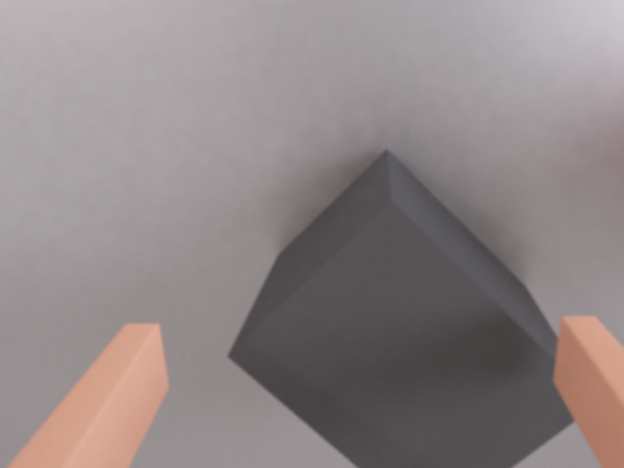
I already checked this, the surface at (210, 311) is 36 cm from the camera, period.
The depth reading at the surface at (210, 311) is 36 cm.
